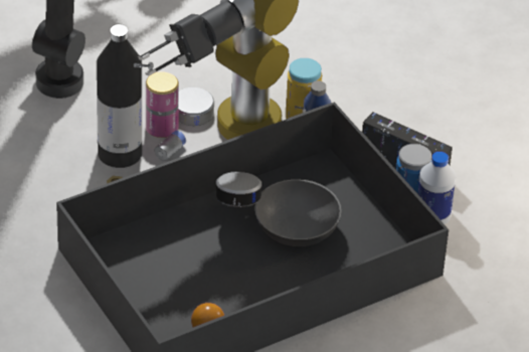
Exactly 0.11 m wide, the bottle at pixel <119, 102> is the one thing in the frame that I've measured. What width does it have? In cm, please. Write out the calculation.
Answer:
Actual span = 11.0 cm (from the question)
No estimate is needed, so the answer is 11.0 cm.
